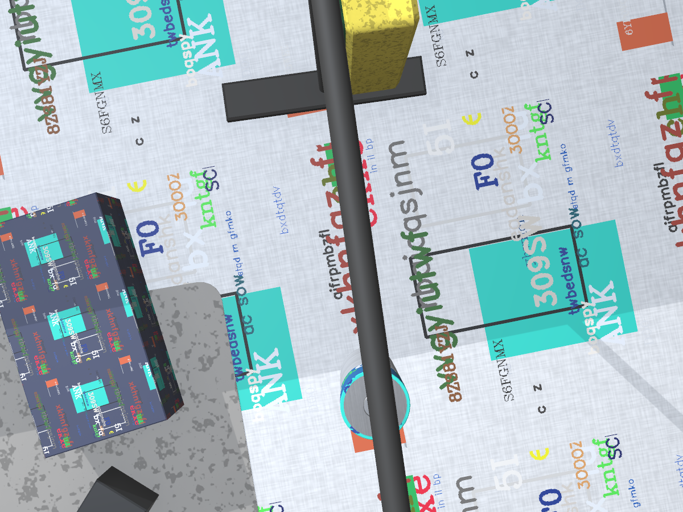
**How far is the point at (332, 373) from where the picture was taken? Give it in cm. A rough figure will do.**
68 cm

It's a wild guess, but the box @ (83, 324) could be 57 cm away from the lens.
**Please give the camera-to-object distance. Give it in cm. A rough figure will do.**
61 cm

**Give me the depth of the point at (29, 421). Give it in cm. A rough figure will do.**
67 cm

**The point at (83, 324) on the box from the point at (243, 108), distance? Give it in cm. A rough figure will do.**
21 cm

